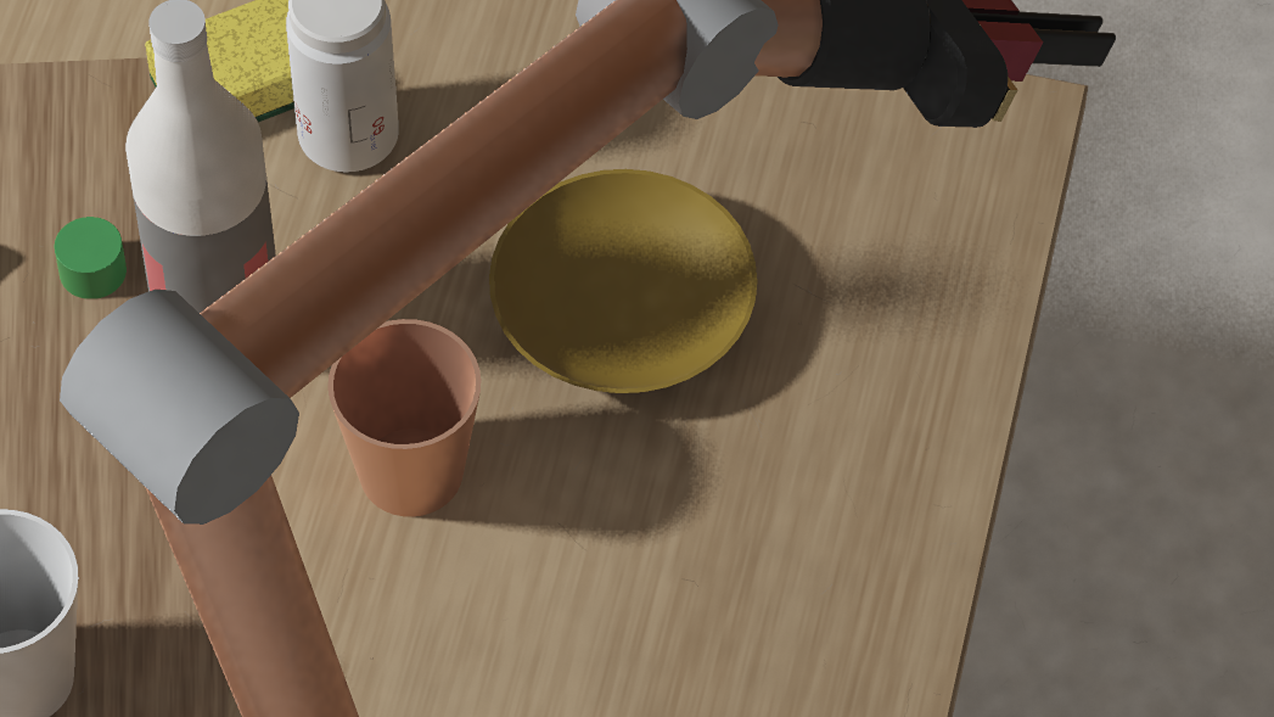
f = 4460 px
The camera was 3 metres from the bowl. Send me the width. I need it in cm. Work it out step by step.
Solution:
Depth = 300.0 cm (your figure)
Opposite edges: (489, 281), (756, 281)
Apparent size = 756 - 489 = 267 px
Real size = depth * apparent size / focal length = 300.0 * 267 / 4460 = 18.0 cm
